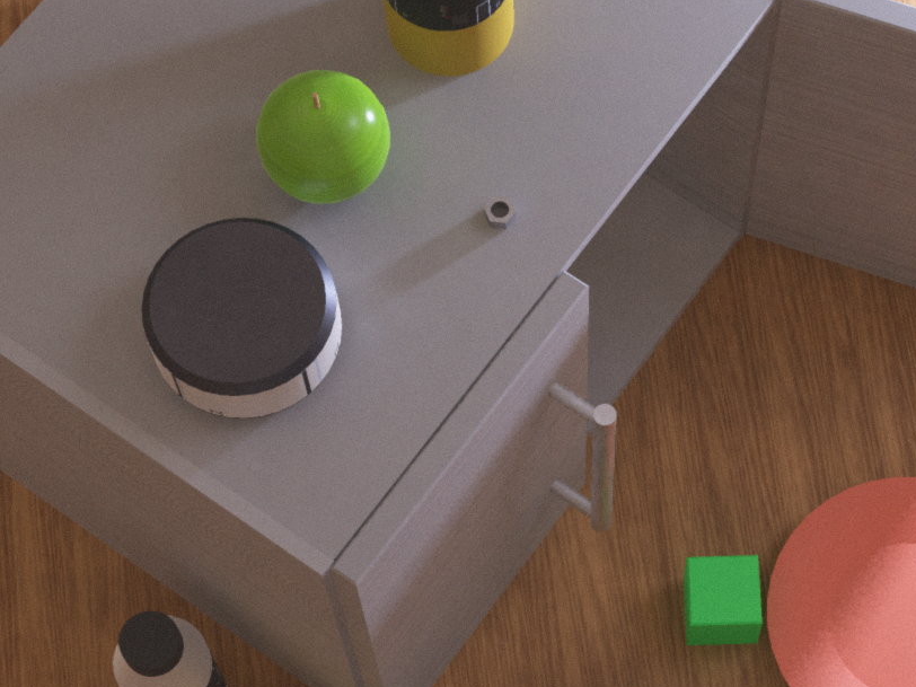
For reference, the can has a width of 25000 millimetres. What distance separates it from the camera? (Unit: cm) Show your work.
25000 millimetres can't be right, so I'll go by the picture.
Physical span: about 8.4 cm
Endpoints: (149, 344), (336, 291)
Span in pixels = sqrt((336 - 149)^2 + (344 - 291)^2) = 194 px
Focal length: about 2410 px
Depth = focal length * physical span / span in pixels = 2410 * 8.4 / 194 = 104.4 cm
